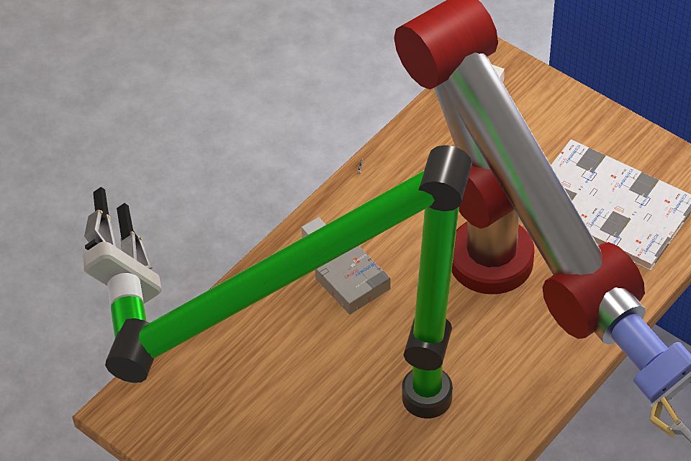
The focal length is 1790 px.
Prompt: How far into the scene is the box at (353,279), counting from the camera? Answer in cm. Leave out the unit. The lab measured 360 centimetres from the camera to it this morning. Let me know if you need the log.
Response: 360

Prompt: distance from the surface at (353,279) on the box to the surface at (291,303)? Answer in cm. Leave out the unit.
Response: 13

